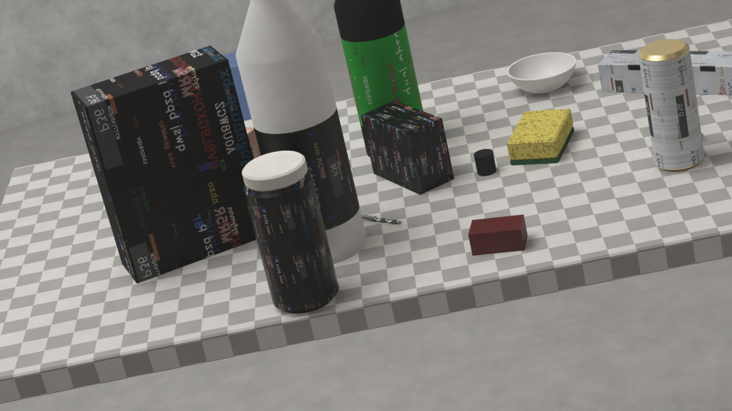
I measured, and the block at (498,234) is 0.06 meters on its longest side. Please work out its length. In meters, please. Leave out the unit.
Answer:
0.06
